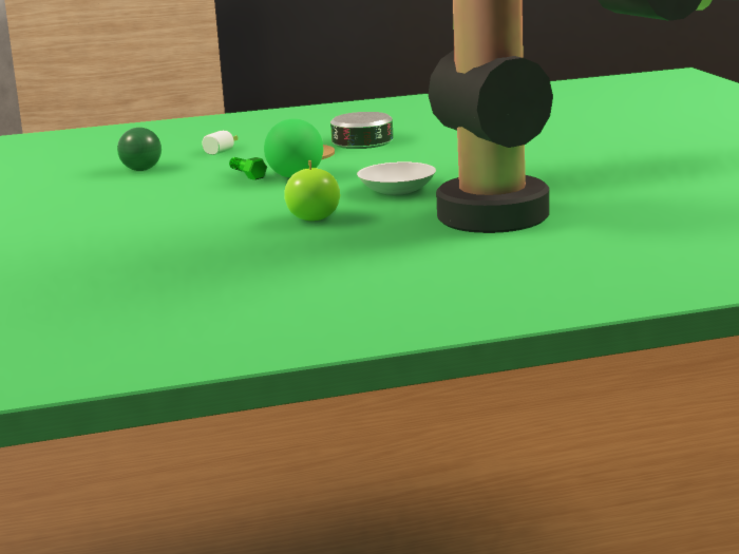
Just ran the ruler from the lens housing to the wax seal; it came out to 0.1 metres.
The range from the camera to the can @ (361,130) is 1.7 metres.
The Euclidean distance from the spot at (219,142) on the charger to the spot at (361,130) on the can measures 0.2 metres.
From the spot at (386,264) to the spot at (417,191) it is 0.3 metres.
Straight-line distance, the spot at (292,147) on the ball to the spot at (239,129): 0.4 metres.
